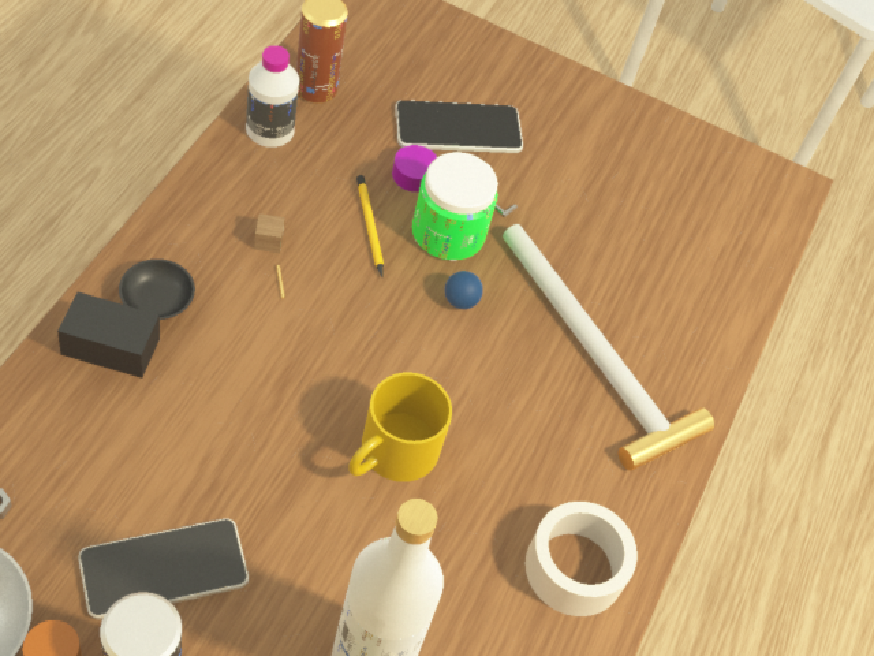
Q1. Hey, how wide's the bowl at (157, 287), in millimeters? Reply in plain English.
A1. The width across the bowl at (157, 287) works out to 77 millimetres.

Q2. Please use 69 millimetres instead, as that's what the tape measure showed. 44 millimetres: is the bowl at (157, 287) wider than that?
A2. yes

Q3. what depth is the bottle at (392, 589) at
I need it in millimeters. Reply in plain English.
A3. The bottle at (392, 589) has a depth from the camera of 942 millimetres.

